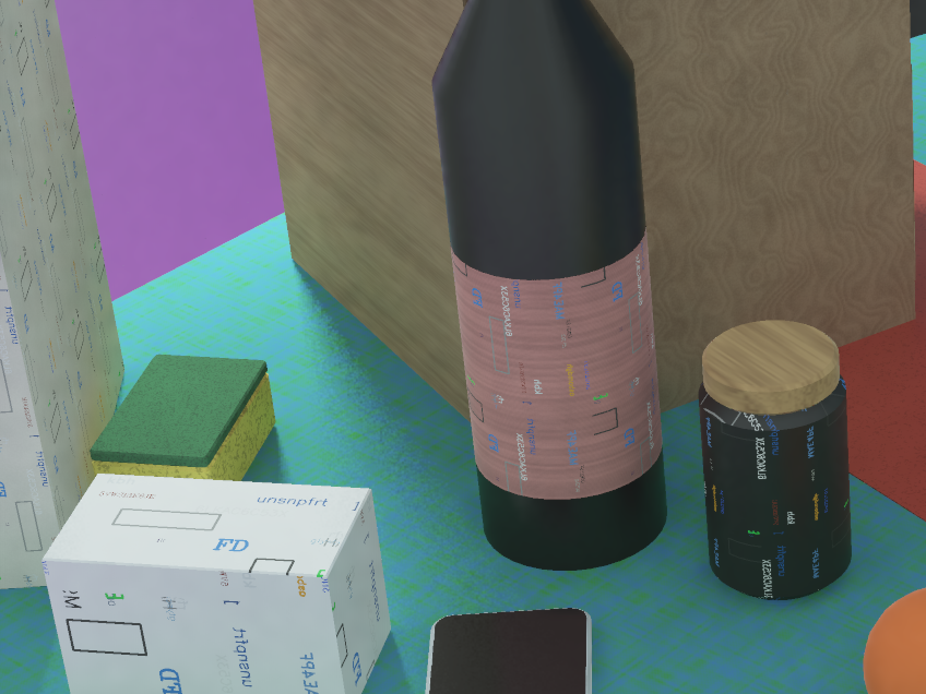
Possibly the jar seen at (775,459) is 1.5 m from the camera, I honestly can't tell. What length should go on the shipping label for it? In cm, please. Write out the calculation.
Distance from the camera ≈ 129.3 cm
Edge pixels: (770, 320), (779, 599)
Size in the image = √((779 − 770)² + (599 − 320)²) = 279 px
Focal length ≈ 2880 px
Physical size = distance from the camera × size in the image ÷ focal length = 129.3 × 279 ÷ 2880 = 12.5 cm
